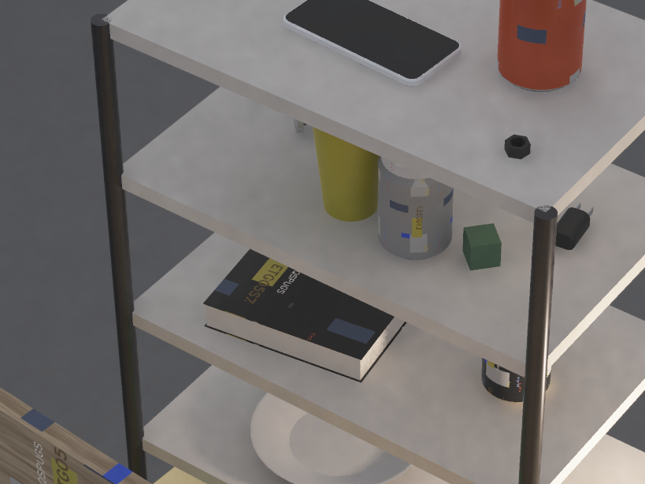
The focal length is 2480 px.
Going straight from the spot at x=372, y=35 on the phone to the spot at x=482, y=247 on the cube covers 0.21 m.
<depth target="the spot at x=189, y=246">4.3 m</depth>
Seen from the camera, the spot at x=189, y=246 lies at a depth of 4.3 m.
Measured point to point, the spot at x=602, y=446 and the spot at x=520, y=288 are 0.4 m apart.
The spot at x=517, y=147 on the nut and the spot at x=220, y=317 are 0.47 m apart.
